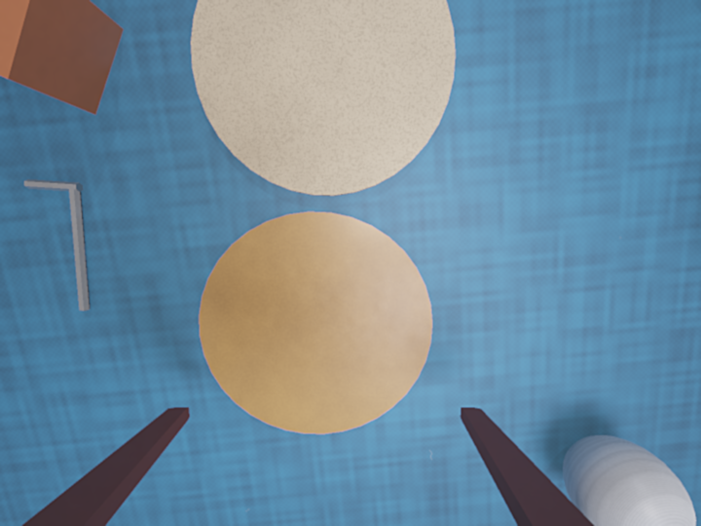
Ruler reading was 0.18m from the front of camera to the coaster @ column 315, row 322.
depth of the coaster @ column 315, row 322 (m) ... 0.18
